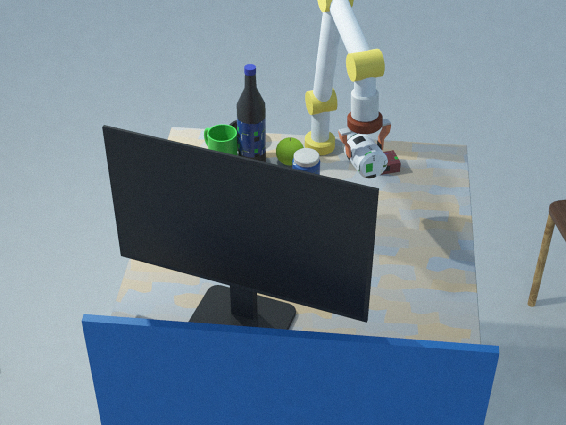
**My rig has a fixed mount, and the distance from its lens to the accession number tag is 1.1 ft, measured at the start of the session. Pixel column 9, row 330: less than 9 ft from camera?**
no

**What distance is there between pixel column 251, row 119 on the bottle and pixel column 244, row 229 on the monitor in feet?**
Approximately 1.9 ft.

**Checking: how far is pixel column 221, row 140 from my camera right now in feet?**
The depth is 8.8 ft.

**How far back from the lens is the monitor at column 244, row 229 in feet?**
About 6.7 ft.

